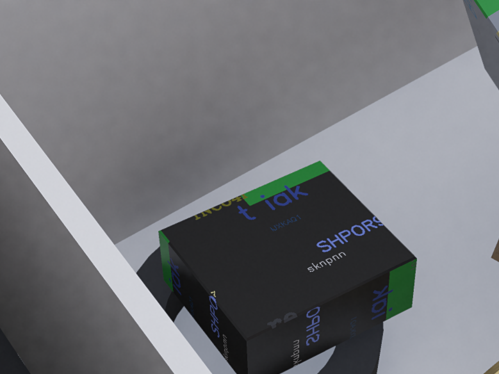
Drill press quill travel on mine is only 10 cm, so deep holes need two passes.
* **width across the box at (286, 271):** 8.8 cm
